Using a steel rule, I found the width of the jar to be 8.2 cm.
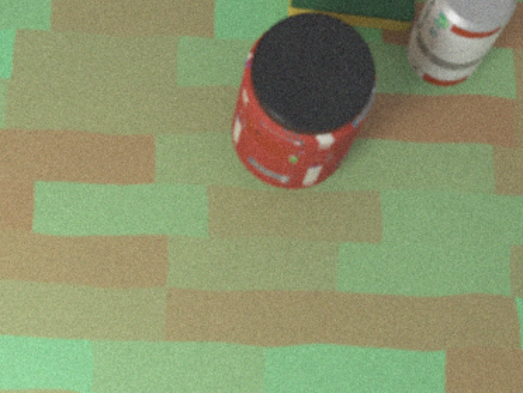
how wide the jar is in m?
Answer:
0.082
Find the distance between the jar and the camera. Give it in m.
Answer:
1.07
